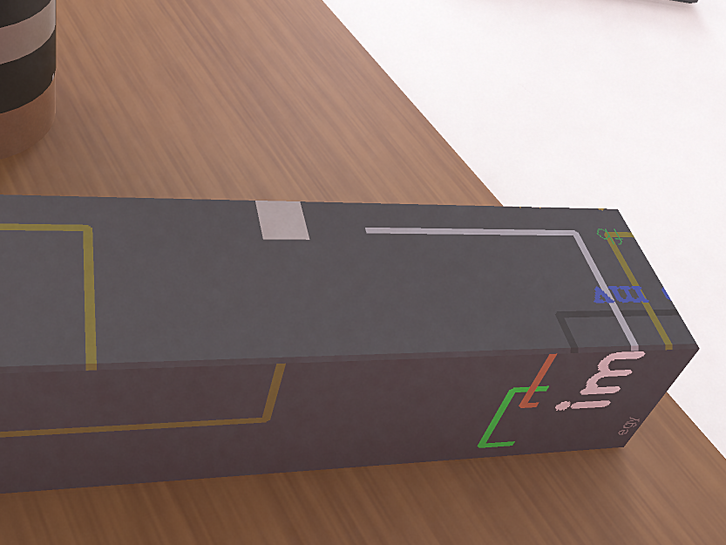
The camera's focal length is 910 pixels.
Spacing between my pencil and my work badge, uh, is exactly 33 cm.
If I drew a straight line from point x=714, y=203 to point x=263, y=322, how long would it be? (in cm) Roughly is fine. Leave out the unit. 22
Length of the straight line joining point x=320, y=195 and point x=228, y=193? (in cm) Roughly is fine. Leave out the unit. 3
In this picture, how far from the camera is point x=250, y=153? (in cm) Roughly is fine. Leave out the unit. 27
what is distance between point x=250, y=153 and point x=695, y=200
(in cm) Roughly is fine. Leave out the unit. 16
